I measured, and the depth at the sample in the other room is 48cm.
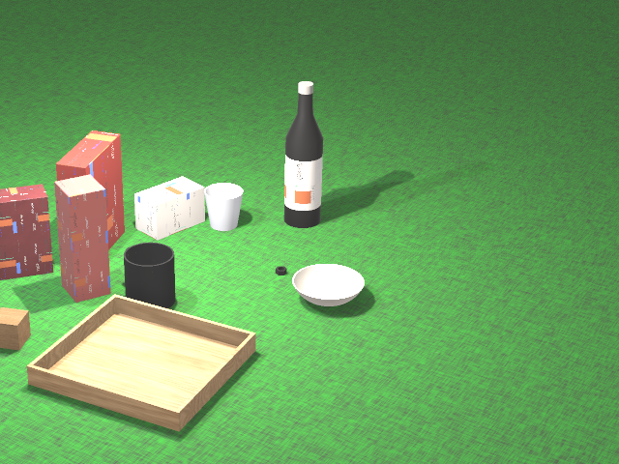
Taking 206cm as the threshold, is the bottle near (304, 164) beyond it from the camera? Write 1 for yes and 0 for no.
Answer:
1
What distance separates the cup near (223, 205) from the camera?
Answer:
approx. 254cm
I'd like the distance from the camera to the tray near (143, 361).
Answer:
approx. 214cm
